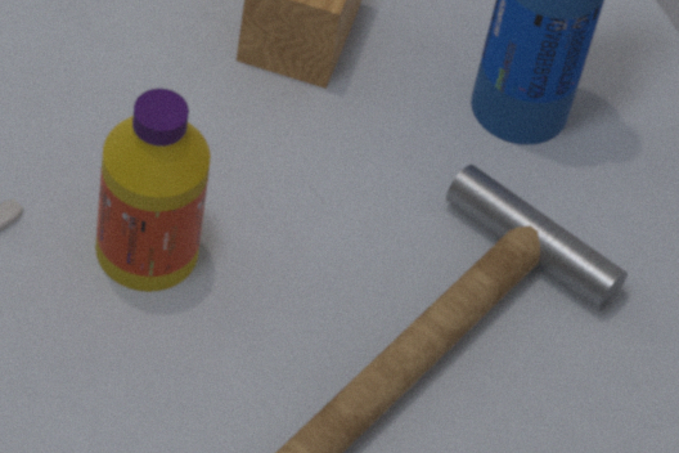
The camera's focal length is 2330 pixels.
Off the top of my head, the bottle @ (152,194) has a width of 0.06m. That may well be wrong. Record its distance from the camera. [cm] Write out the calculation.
Real span: about 5.8 cm
Endpoints: (100, 184), (205, 195)
Apparent span = sqrt((205 - 100)^2 + (195 - 184)^2) = 106 px
Depth = focal length * real span / apparent span = 2330 * 5.8 / 106 = 127.5 cm
